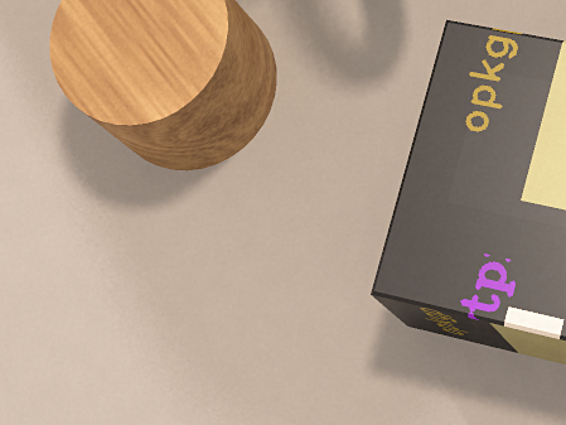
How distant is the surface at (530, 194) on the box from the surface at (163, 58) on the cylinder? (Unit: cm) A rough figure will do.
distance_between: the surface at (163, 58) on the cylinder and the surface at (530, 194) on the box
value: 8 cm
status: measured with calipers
8 cm
